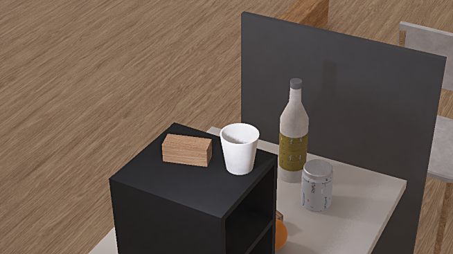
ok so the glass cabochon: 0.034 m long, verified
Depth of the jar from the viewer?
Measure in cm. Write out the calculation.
Physical size ≈ 13.4 cm
Edge pixels: (314, 210), (318, 159)
Apparent size = √((318 - 314)² + (210 - 159)²) = 51 px
Focal length ≈ 790 px
Distance = focal length · physical size / apparent size = 790 · 13.4 / 51 = 207.6 cm
